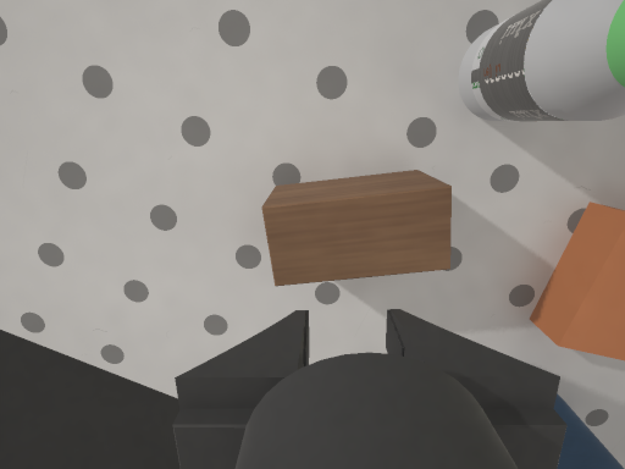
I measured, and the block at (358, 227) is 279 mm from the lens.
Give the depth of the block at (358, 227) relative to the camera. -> 279 mm
